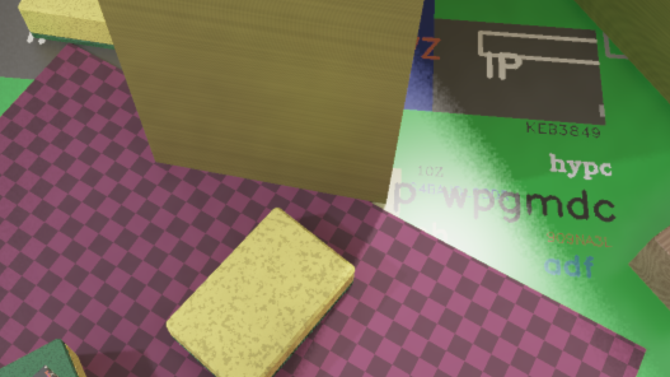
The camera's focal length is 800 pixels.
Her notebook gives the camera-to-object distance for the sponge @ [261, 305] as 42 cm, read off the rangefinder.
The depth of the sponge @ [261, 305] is 42 cm.
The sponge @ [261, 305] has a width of 6 cm.
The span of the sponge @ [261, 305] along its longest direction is 8.9 cm.
